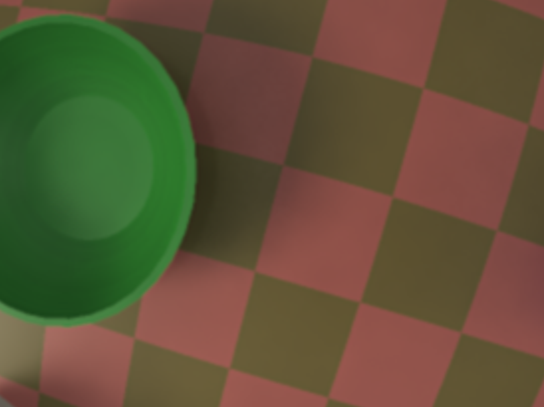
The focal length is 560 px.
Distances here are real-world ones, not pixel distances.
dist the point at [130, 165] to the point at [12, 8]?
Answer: 9.2 cm
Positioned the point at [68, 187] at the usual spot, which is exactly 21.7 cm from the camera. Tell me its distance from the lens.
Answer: 21.7 cm
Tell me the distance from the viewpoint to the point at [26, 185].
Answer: 21.9 cm
